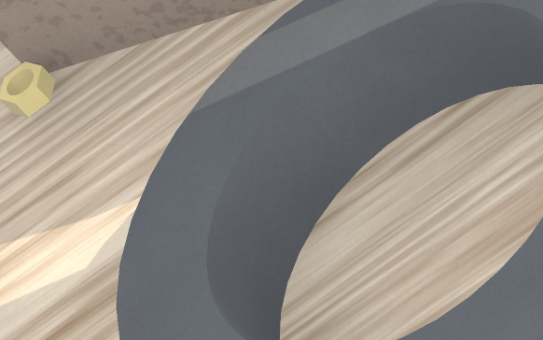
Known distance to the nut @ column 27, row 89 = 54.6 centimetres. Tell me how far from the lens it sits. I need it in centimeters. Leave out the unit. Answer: 54.6
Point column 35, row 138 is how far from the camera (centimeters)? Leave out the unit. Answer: 54.4
